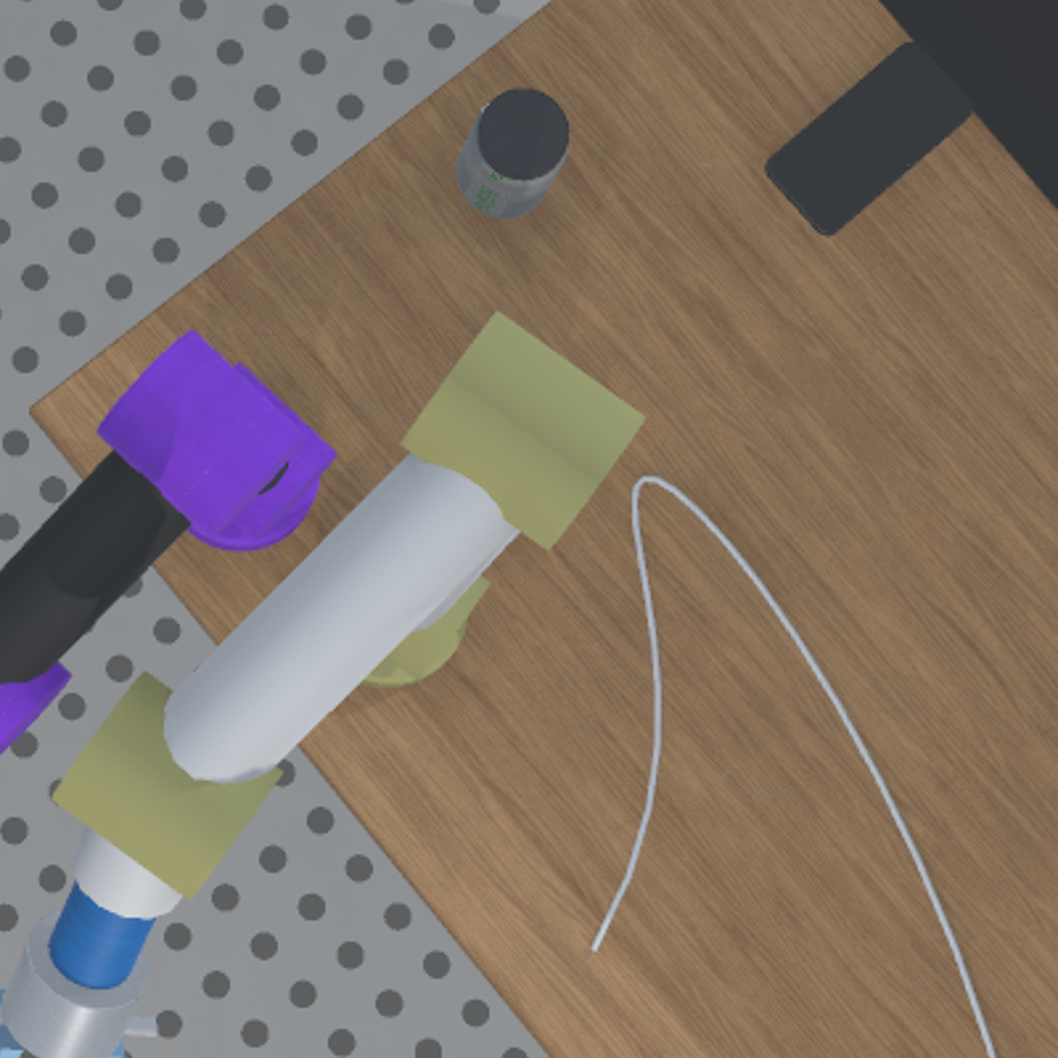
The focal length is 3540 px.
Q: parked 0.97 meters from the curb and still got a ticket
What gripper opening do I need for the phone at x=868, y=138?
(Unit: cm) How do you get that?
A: Depth ≈ 249.7 cm
Edges: (836, 100), (901, 176)
Span in the image = √((901 − 836)² + (176 − 100)²) = 100 px
Physical span = depth × span in the image / focal length = 249.7 × 100 / 3540 = 7.1 cm
